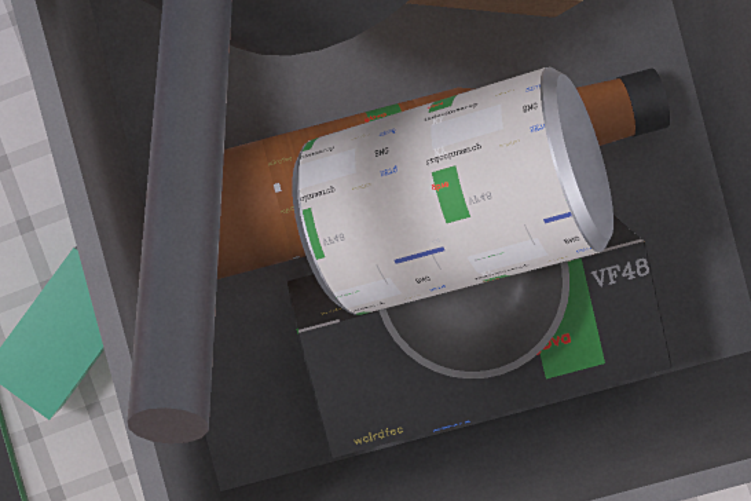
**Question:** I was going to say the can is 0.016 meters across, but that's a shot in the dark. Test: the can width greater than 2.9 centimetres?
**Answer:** yes

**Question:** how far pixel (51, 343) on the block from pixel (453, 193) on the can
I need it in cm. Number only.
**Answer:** 25.4

